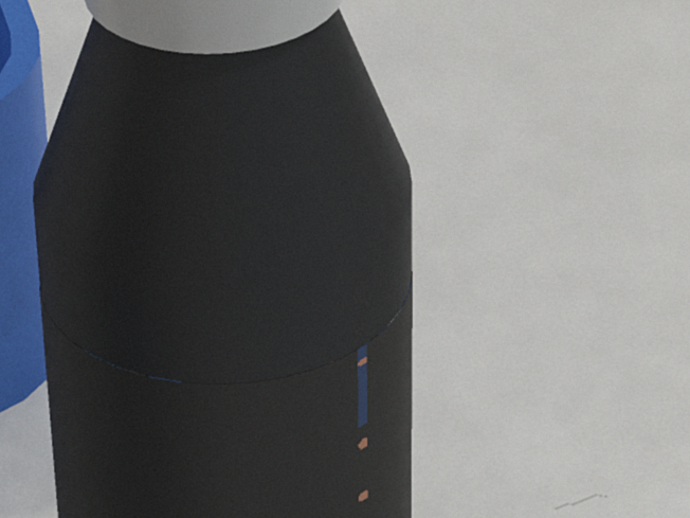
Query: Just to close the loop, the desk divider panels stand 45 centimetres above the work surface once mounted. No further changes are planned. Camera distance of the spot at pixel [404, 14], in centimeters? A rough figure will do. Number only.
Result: 57
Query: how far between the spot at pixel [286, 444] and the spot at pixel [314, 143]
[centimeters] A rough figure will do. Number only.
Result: 4
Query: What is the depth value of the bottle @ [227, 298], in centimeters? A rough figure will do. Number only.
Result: 34
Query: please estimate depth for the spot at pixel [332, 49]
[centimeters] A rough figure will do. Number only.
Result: 34
